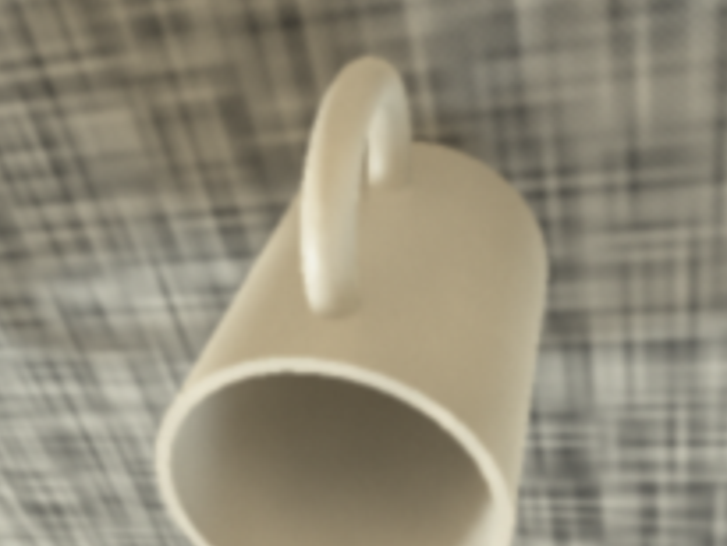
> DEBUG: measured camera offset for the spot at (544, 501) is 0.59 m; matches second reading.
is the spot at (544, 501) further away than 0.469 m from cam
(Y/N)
Y.
